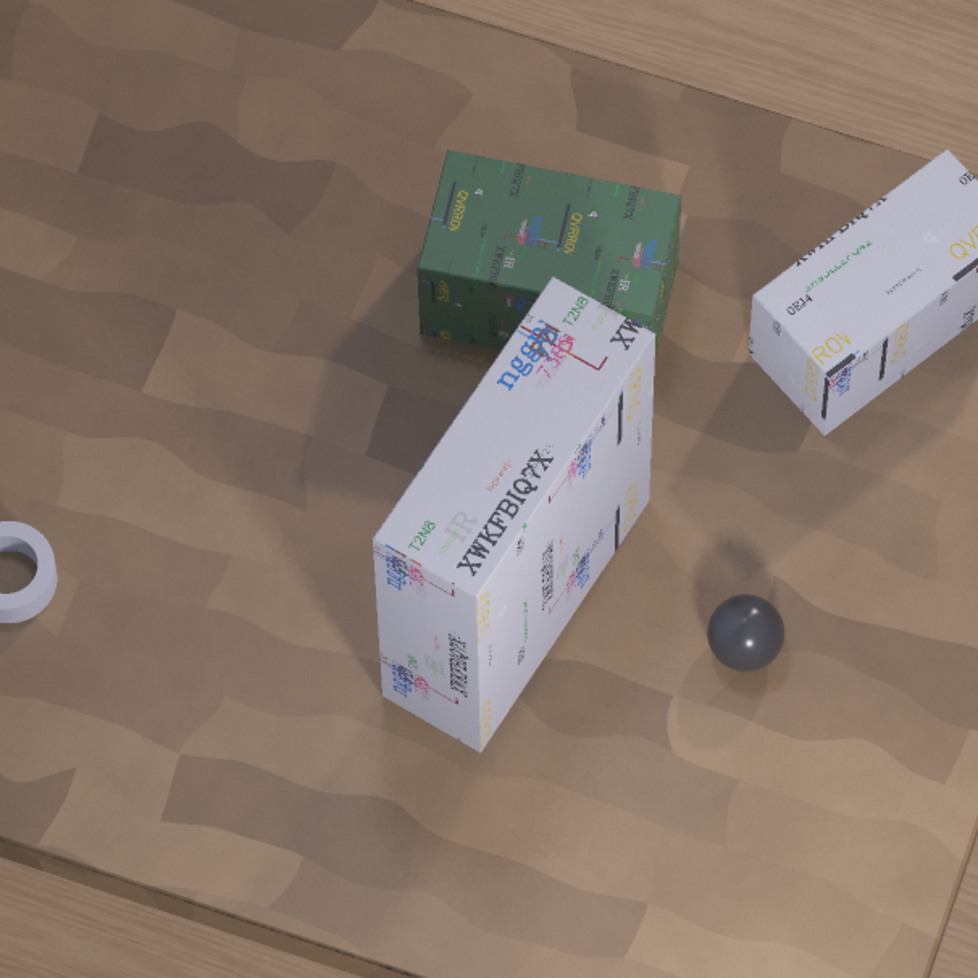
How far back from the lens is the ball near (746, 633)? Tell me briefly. 3.16 m, roughly.
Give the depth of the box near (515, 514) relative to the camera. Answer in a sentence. I'd estimate 3.01 m.
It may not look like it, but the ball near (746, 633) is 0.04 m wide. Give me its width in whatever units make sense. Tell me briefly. 0.04 m
